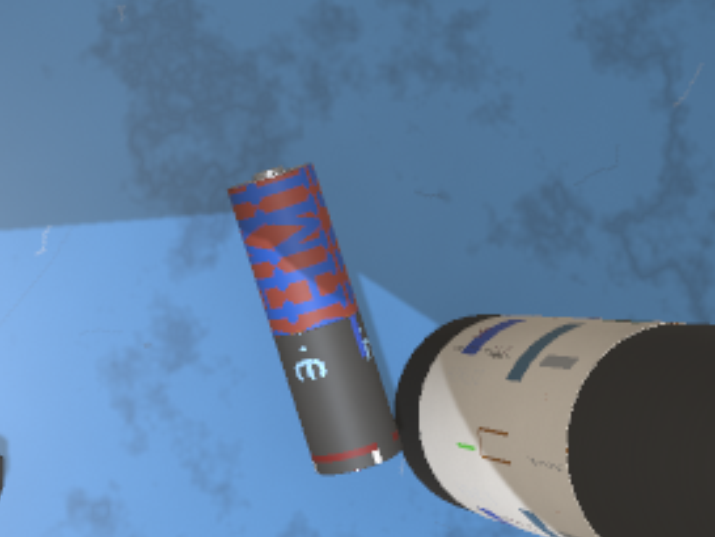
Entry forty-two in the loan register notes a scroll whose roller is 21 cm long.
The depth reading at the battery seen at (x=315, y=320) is 35 cm.
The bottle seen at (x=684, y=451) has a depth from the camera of 28 cm.
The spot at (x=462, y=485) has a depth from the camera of 35 cm.
